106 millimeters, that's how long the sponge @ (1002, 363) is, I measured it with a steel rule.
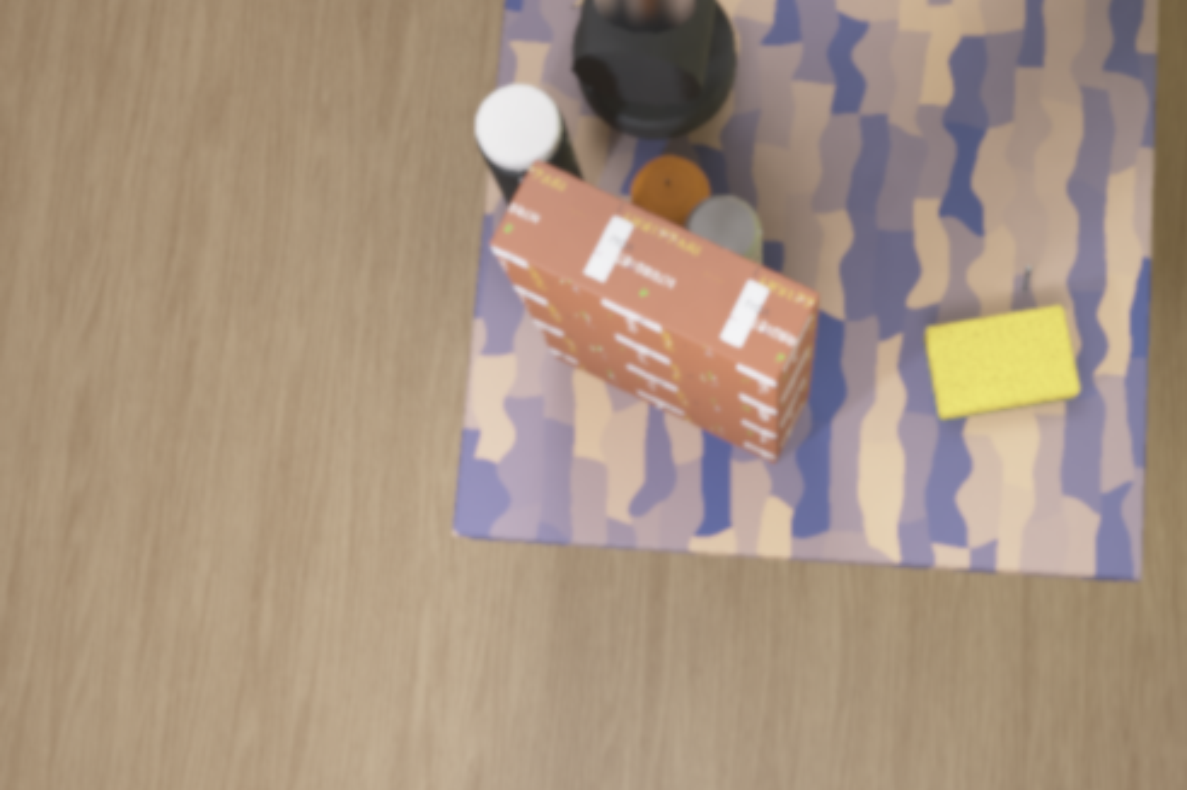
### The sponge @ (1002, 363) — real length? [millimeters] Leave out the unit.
106

